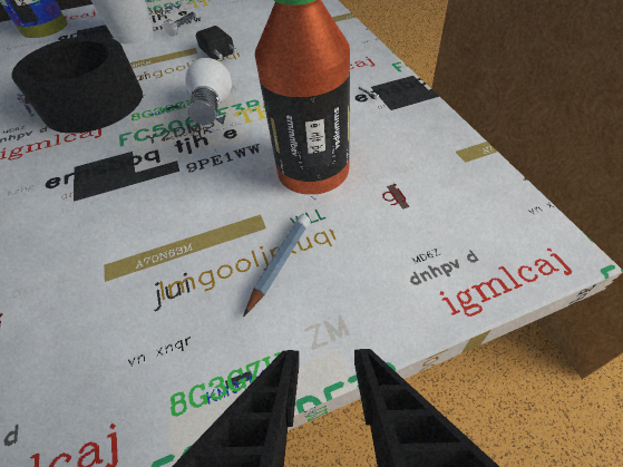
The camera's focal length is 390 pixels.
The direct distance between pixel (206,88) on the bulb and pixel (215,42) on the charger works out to 12 cm.
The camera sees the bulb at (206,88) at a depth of 36.2 cm.
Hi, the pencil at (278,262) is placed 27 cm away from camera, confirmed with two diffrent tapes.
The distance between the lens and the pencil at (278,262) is 27 cm.
